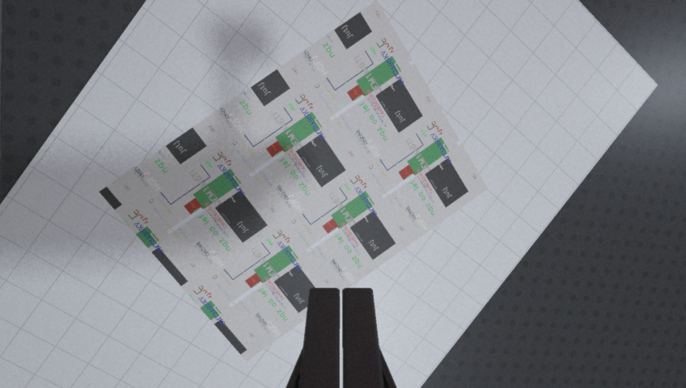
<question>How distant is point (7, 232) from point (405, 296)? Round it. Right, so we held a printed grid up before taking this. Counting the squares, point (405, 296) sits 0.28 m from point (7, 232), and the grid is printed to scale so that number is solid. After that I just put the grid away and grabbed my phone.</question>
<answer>0.28 m.</answer>
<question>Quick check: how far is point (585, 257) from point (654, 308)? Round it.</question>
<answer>0.09 m.</answer>
